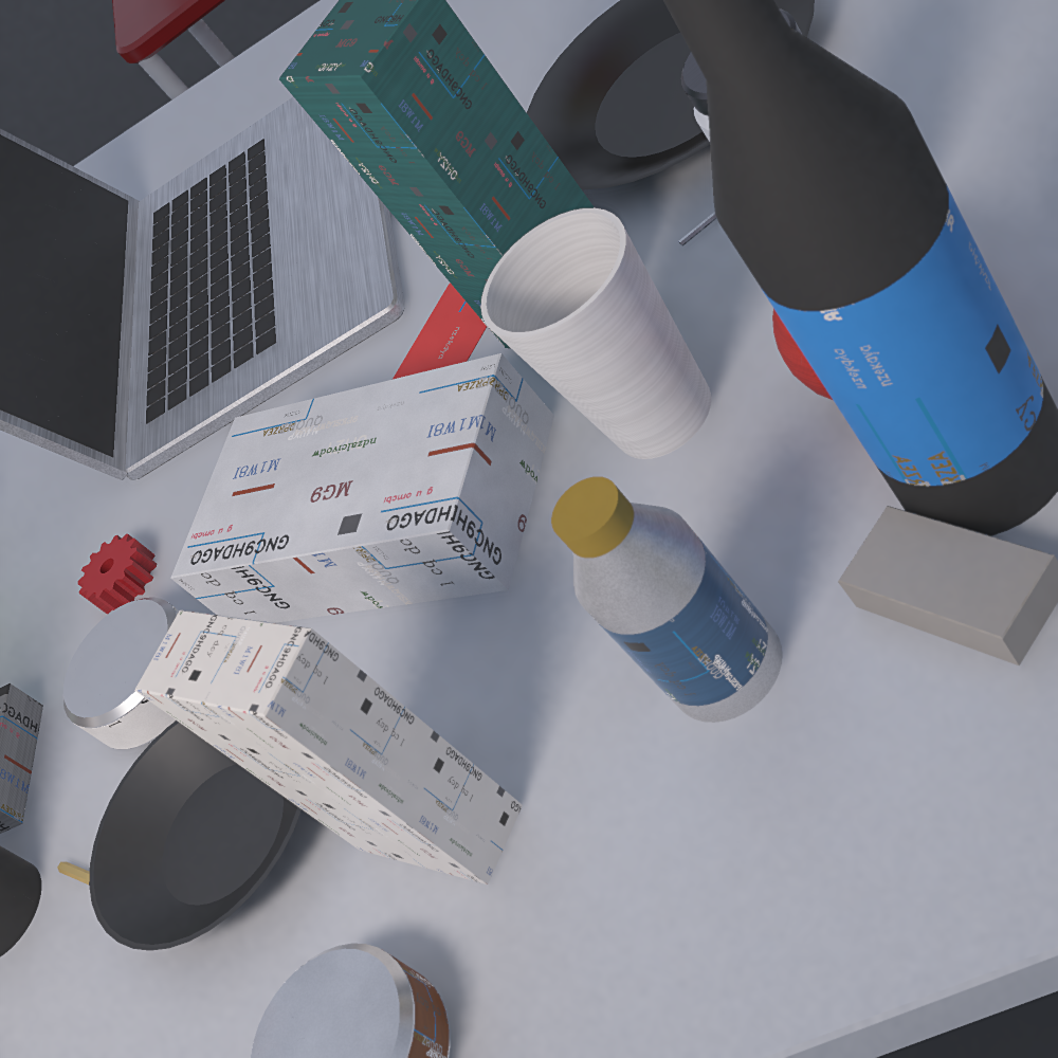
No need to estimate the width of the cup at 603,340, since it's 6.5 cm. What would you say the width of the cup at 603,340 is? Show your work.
Actual size = 6.5 cm (from the question)
Answer: 6.5 cm
